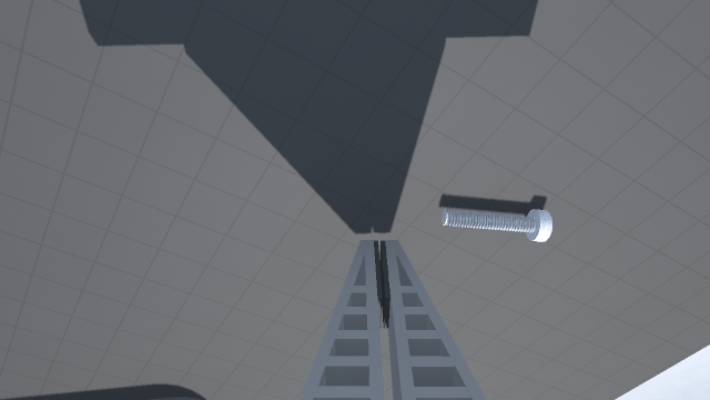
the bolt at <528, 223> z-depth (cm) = 17.9
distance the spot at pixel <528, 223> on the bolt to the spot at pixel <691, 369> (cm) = 214.6
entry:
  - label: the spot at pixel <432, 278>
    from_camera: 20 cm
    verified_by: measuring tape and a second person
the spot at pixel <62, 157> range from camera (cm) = 15.8
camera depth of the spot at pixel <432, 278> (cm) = 20
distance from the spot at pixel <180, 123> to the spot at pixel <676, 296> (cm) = 20.7
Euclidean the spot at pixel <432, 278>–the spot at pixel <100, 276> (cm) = 12.7
